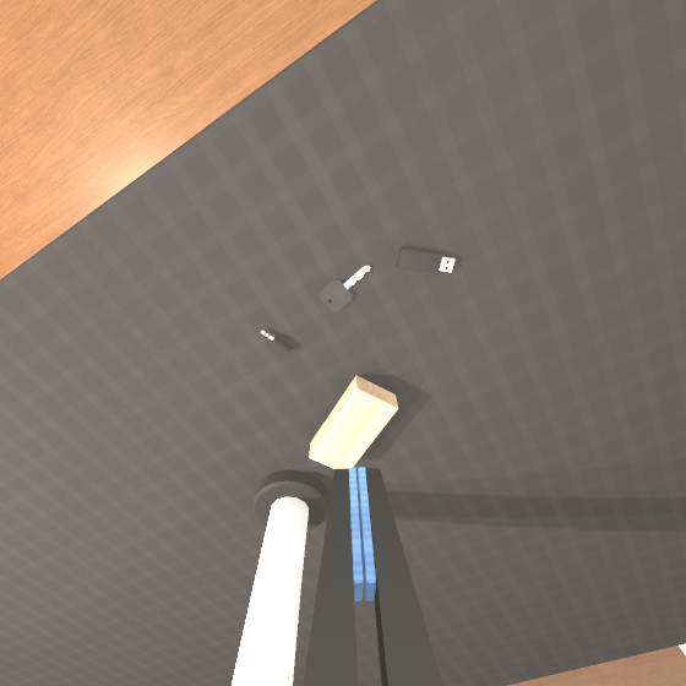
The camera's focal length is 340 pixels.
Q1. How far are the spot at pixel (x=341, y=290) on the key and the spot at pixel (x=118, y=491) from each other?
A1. 15 inches

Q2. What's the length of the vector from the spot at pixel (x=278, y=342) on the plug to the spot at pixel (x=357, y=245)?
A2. 4.6 inches

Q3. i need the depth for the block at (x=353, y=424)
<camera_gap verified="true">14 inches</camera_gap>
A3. 14 inches

